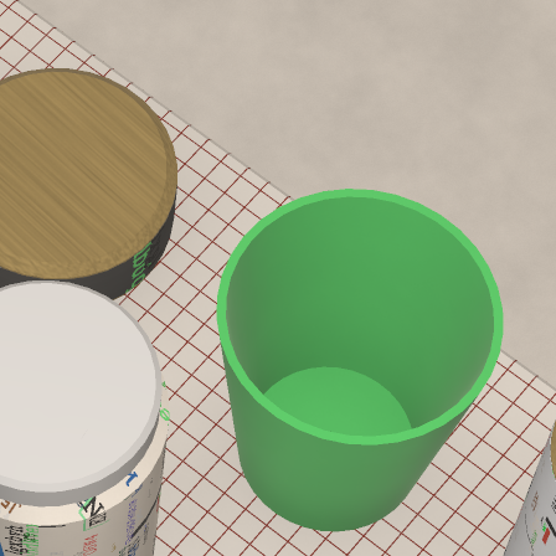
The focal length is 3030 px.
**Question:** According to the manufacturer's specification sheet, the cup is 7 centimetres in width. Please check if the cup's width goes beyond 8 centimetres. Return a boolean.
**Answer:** false

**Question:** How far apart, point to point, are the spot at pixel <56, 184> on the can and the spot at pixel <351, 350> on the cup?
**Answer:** ~9 centimetres

